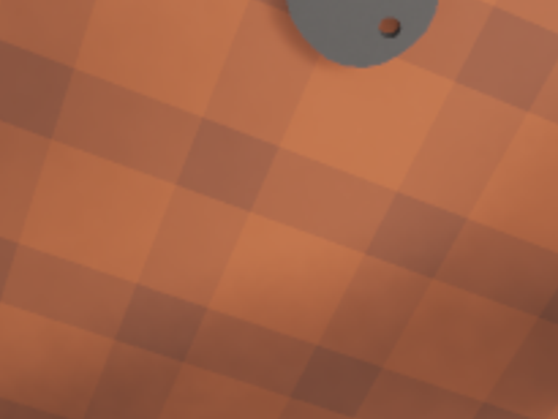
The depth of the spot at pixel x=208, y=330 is 18.6 cm.
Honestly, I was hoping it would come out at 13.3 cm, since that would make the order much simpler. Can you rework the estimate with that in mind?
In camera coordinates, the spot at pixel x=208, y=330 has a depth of 18.6 cm.
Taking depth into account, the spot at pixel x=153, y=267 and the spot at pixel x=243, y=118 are 3.9 cm apart.
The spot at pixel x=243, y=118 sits 16.2 cm from the camera.
